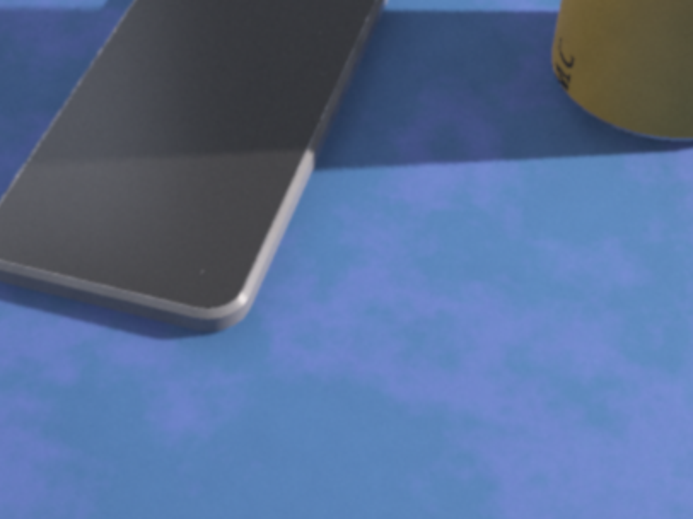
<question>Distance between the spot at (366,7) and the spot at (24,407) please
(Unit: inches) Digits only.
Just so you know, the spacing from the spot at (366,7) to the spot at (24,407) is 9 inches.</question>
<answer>9</answer>
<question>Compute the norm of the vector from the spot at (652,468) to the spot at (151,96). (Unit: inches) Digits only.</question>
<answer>9.3</answer>
